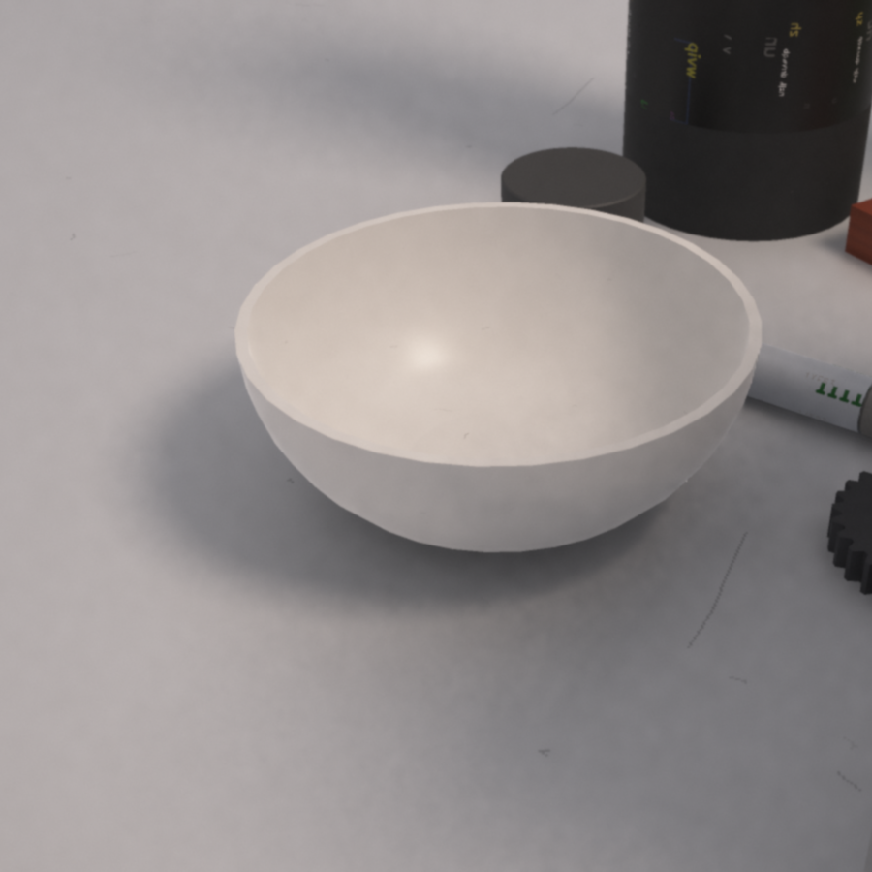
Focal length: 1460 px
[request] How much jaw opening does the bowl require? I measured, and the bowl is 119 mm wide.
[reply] 119 mm
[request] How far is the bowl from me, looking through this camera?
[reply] 422 mm
